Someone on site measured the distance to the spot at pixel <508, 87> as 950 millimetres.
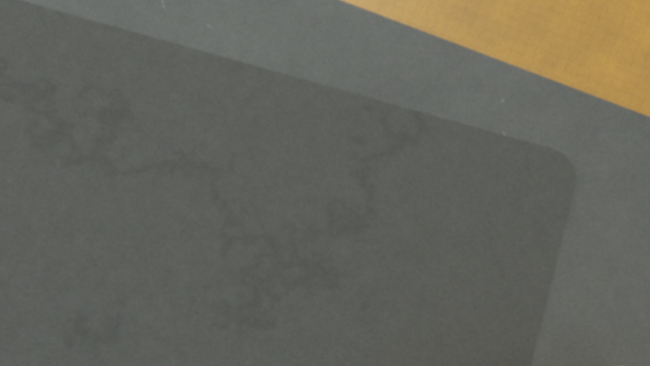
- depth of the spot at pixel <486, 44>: 1860 millimetres
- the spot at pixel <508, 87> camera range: 950 millimetres
